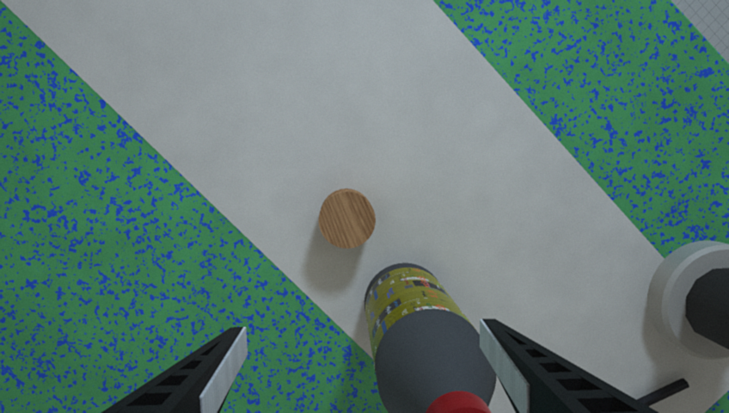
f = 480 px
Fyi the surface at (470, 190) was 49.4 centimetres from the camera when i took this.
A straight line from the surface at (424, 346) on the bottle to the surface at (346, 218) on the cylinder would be 16.7 centimetres long.
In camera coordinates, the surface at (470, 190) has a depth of 49.4 centimetres.
